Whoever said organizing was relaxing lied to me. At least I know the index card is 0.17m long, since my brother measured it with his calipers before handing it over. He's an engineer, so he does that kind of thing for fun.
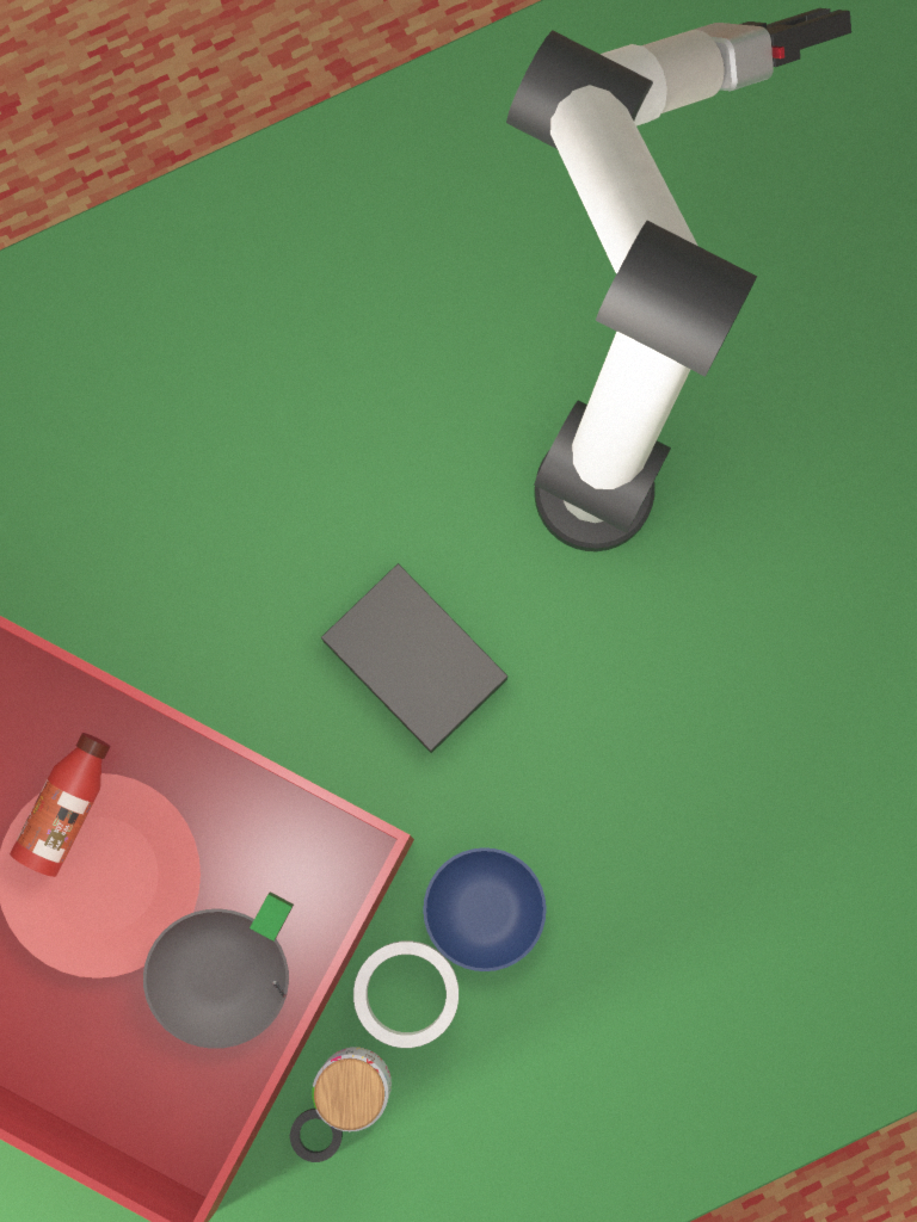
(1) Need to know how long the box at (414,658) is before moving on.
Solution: It's about 0.15m long.
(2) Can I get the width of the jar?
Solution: It measures about 0.07m.
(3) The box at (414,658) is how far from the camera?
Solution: Maybe 2.48m.
